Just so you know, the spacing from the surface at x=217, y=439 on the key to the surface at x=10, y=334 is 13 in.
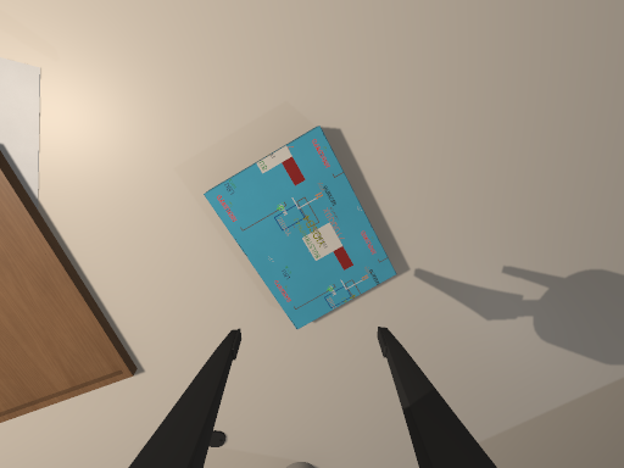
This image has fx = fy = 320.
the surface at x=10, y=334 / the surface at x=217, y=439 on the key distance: 13 in
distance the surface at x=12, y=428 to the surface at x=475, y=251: 29 in
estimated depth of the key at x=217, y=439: 20 in
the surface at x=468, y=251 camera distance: 18 in
